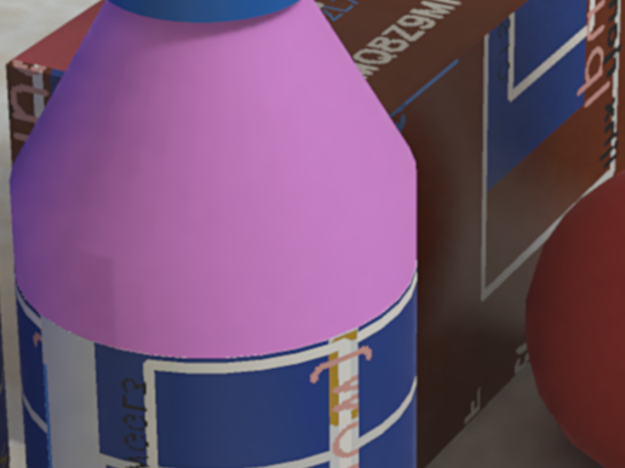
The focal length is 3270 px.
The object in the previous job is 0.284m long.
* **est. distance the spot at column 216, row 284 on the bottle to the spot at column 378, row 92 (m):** 0.104
